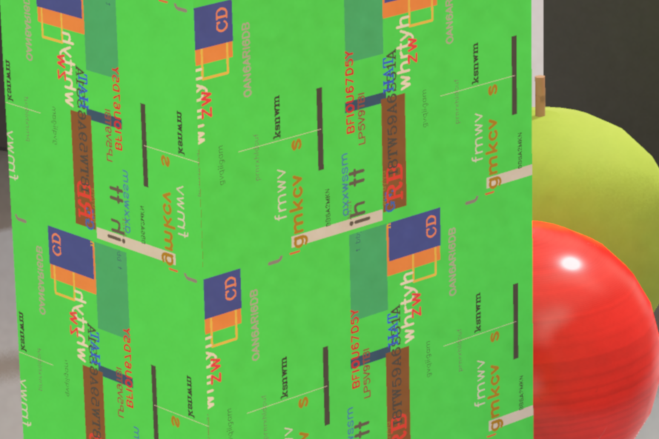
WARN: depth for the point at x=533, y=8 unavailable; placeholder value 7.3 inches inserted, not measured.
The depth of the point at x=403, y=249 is 27.4 inches.
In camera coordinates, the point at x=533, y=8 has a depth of 48.4 inches.
